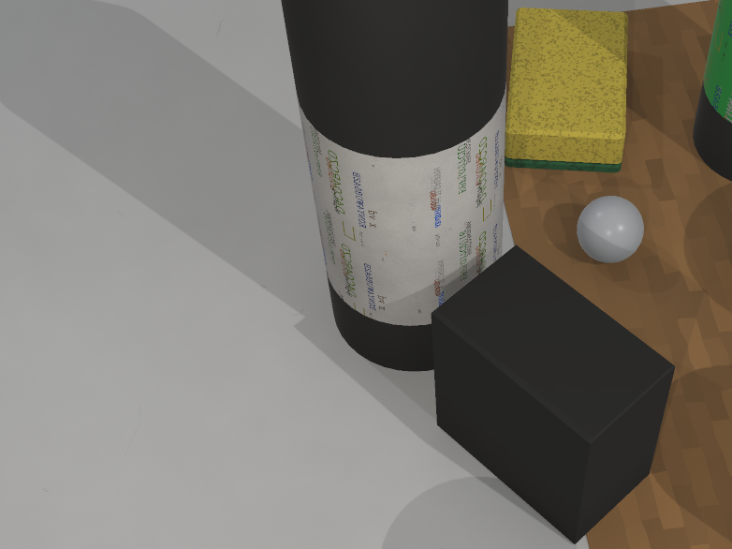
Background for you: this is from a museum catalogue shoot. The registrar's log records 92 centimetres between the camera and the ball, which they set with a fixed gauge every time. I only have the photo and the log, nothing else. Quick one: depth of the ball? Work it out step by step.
Depth ~ 92.0 cm (from the question)
Answer: 92.0 cm
